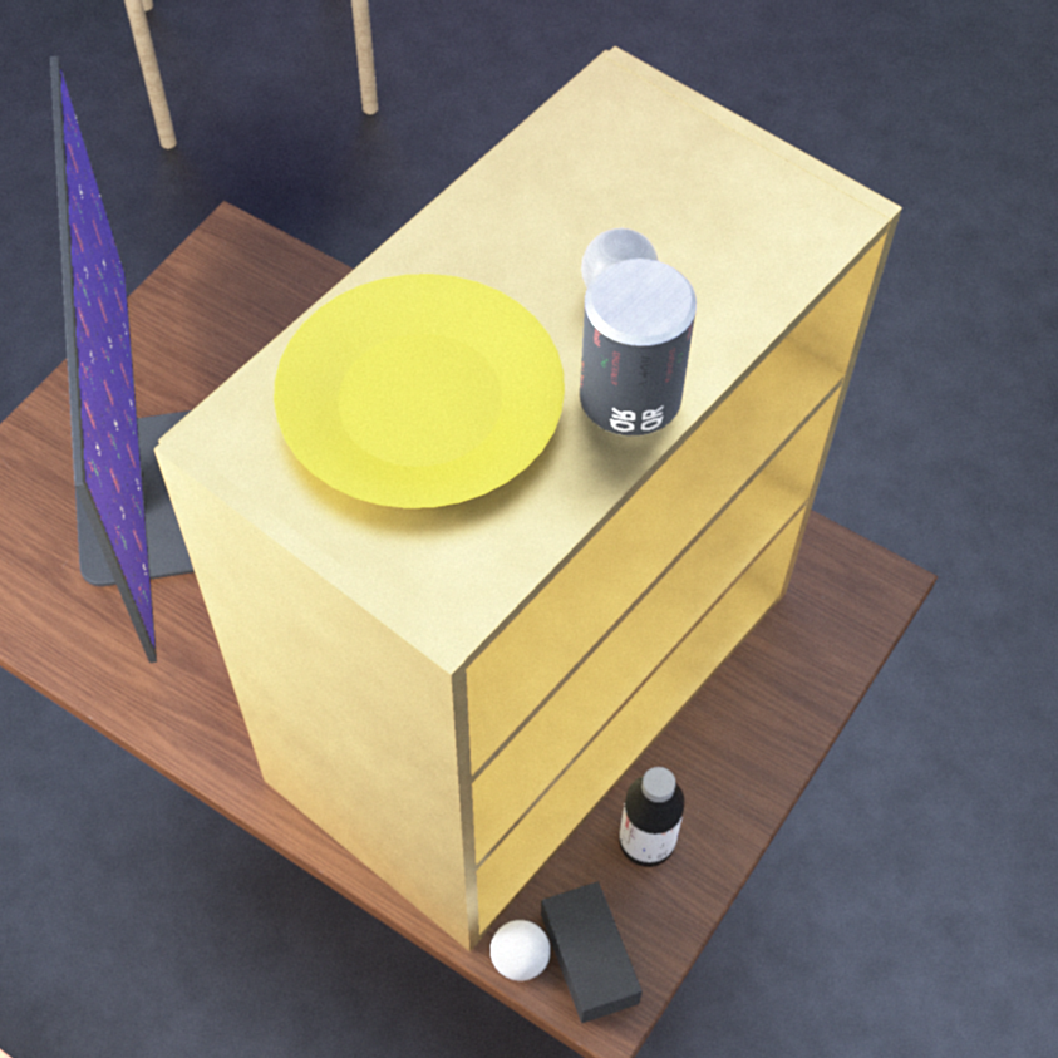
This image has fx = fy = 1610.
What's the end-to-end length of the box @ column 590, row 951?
~12.2 cm

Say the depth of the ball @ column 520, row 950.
~151.6 cm

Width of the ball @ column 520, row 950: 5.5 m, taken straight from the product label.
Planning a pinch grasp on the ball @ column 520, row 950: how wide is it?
About 5.5 cm, going by the photo. Is 5.5 m a typo?

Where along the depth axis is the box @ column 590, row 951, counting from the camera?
~152.5 cm

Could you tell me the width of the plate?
~20.7 cm

